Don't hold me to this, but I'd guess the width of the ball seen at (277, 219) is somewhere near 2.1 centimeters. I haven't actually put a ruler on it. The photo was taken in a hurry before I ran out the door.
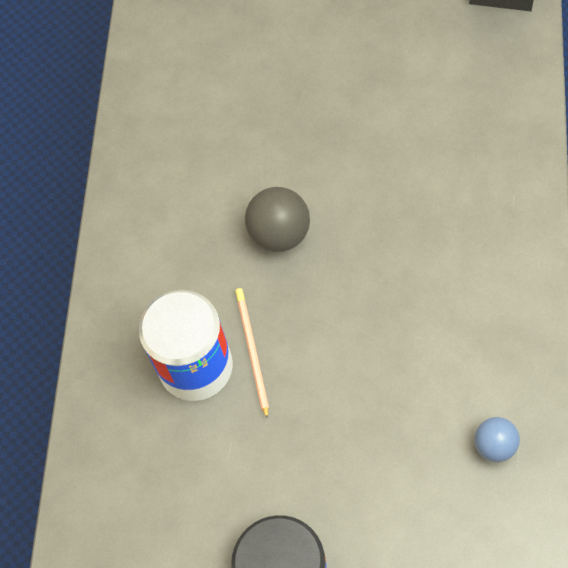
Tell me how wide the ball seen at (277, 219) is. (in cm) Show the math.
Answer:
Distance from the camera ≈ 118.6 cm
Opposite edges: (245, 219), (309, 219)
Apparent span = 309 - 245 = 64 px
Focal length ≈ 1180 px
True span = distance from the camera · apparent span / focal length = 118.6 · 64 / 1180 = 6.4 cm
